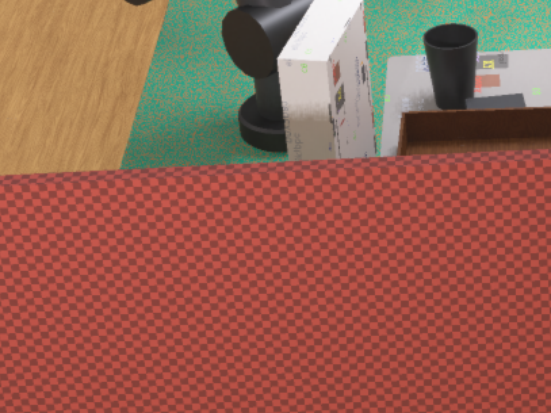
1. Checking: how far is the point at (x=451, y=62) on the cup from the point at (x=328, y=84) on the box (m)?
Approximately 0.31 metres
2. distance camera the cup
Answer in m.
Approximately 2.69 metres
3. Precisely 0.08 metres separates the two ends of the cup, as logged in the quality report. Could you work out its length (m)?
0.08 metres
